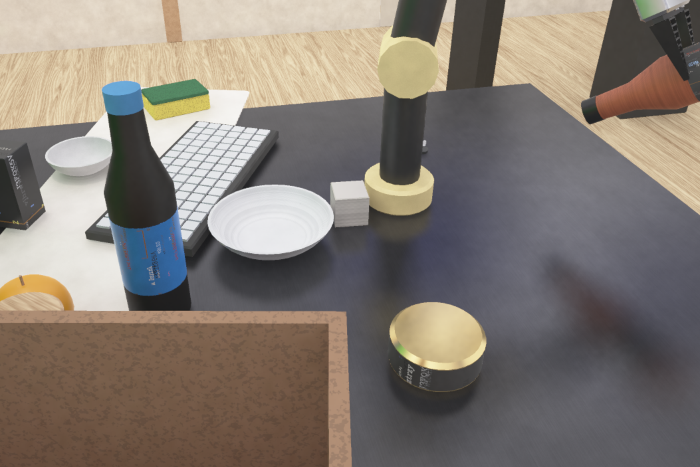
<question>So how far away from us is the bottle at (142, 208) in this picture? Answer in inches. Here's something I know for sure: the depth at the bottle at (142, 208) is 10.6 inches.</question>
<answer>10.6 inches.</answer>
